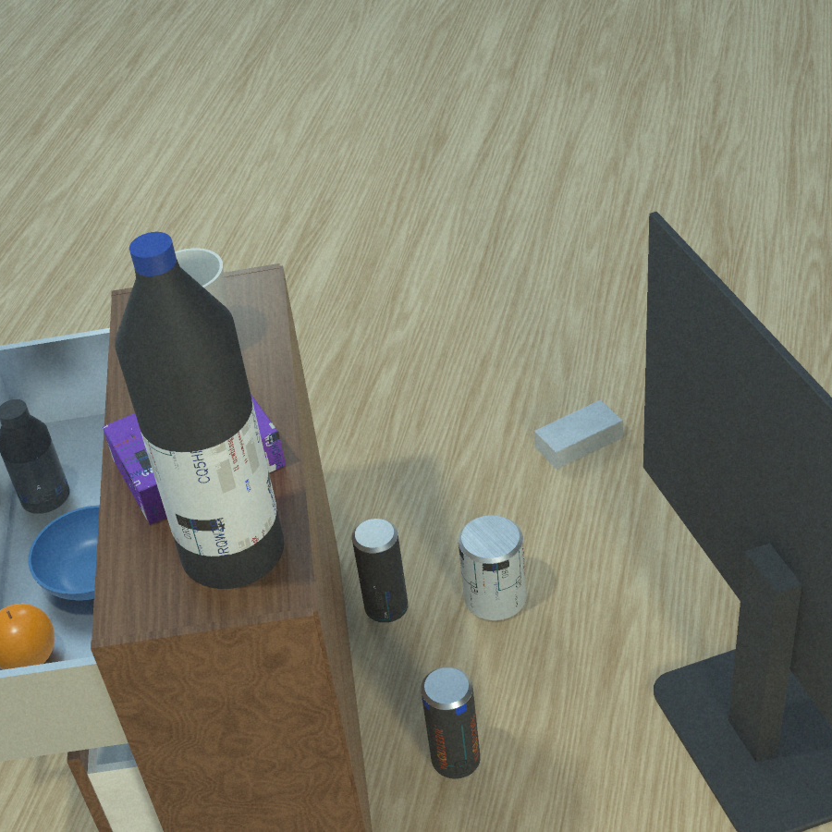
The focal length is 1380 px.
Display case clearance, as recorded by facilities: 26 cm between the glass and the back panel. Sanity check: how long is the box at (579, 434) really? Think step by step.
Distance from the camera: about 179.8 cm
Endpoints: (540, 452), (616, 415)
Apparent size = sqrt((616 - 540)^2 + (452 - 415)^2) = 85 px
True size = distance from the camera * apparent size / focal length = 179.8 * 85 / 1380 = 11.1 cm
